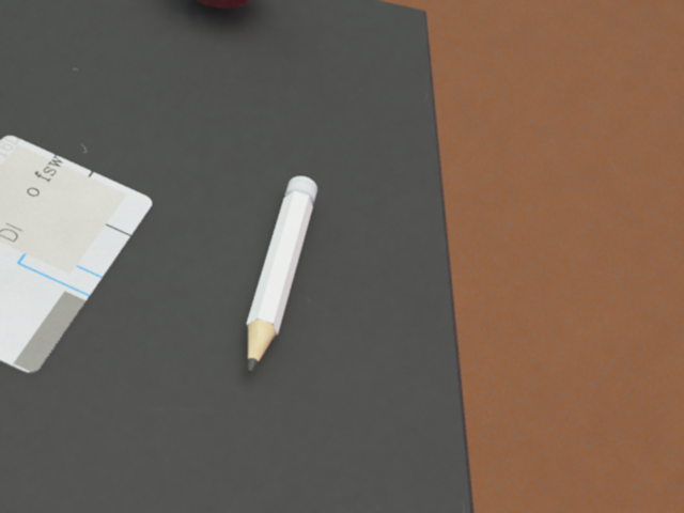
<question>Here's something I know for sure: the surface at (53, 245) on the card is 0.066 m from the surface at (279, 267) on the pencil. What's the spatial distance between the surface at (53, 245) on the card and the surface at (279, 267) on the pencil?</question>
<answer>0.066 m</answer>
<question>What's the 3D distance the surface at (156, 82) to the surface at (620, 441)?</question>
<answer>1.015 m</answer>
